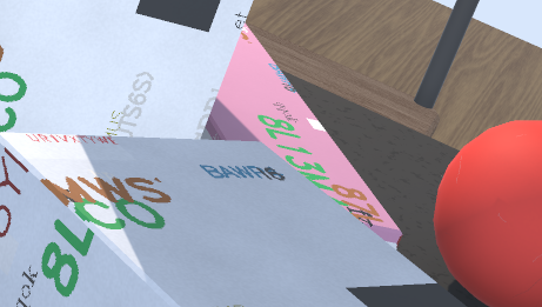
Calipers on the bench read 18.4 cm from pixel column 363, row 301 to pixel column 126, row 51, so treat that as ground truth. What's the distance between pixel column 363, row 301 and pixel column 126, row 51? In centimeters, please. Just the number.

18.4

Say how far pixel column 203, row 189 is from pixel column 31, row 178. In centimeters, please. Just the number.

5

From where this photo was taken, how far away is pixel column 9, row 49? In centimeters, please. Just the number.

55

